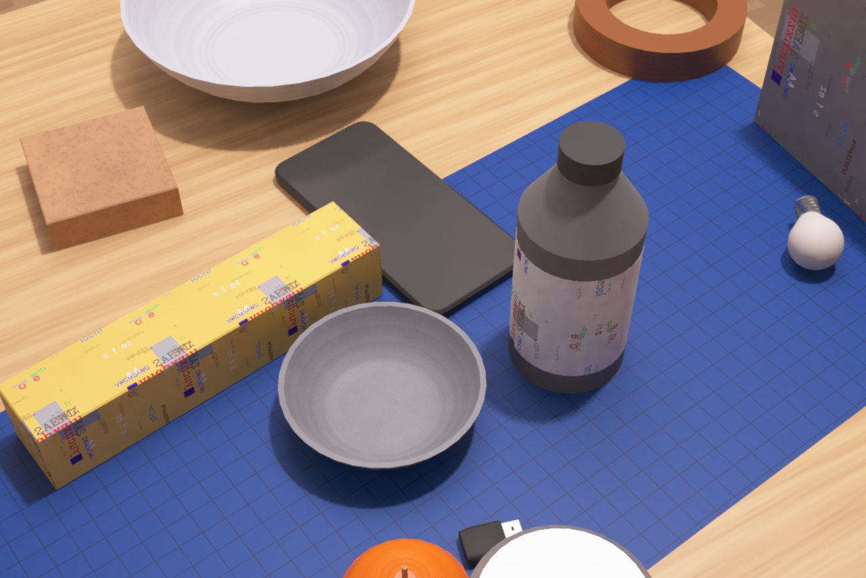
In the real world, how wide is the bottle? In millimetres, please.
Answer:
approximately 60 millimetres
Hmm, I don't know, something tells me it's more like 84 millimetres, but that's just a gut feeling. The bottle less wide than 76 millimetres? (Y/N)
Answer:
Y
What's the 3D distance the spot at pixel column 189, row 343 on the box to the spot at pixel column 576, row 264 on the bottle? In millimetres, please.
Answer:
approximately 198 millimetres
